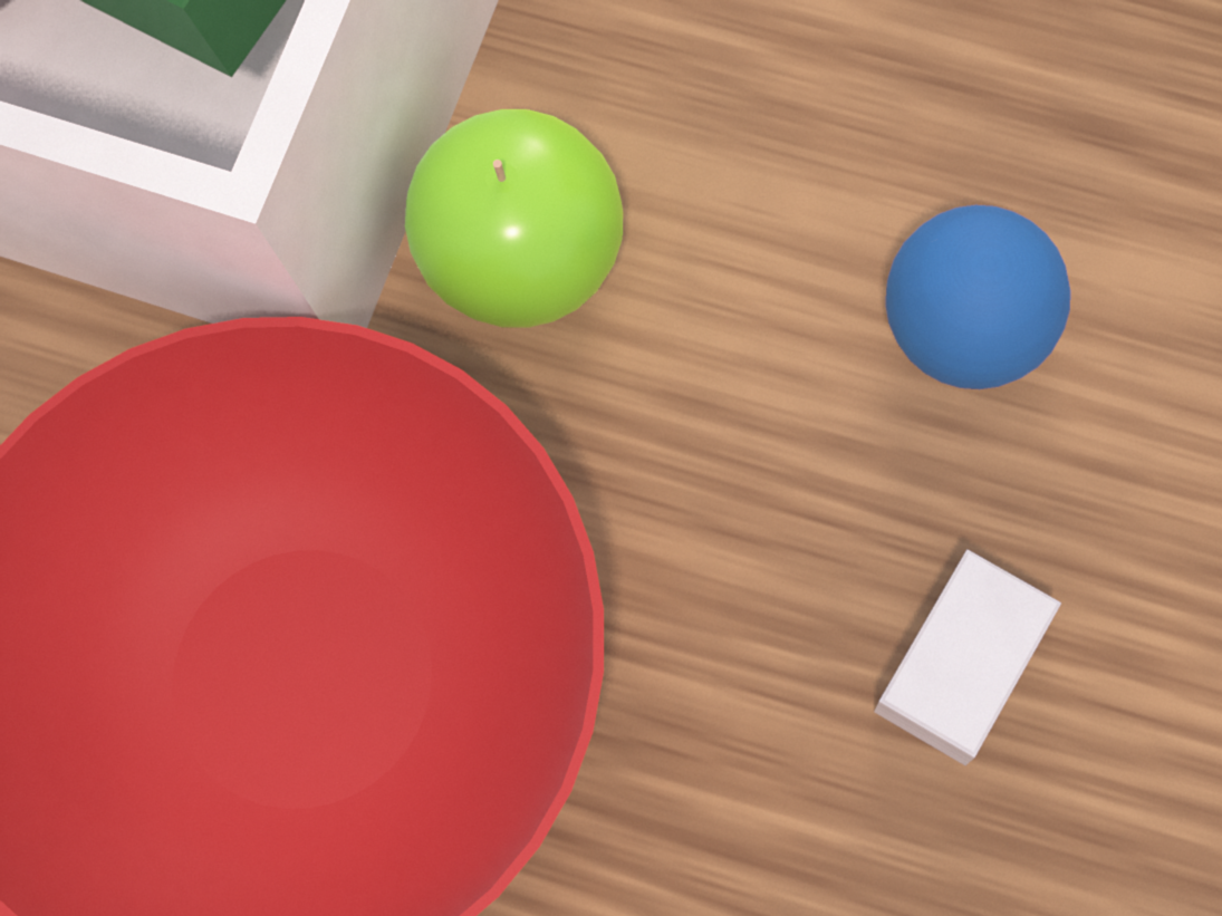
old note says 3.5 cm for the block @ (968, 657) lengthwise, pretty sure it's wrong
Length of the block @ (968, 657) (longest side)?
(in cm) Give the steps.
Distance ≈ 54.8 cm
Endpoints: (921, 739), (1014, 576)
Size in the image = sqrt((1014 - 921)^2 + (739 - 576)^2) = 188 px
Focal length ≈ 1850 px
Physical size = distance * size in the image / focal length = 54.8 * 188 / 1850 = 5.6 cm
